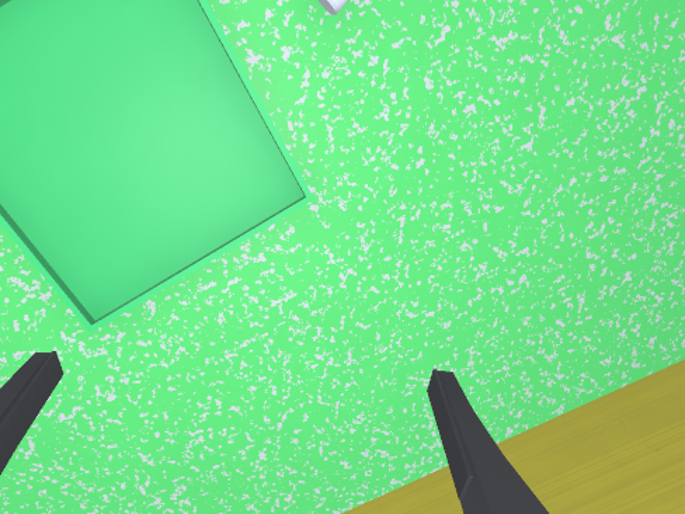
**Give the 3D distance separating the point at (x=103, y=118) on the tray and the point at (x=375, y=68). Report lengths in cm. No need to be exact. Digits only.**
21

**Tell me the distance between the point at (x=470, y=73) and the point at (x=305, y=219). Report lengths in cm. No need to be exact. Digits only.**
18

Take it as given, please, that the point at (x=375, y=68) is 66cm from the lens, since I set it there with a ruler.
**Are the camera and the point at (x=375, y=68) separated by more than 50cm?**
yep

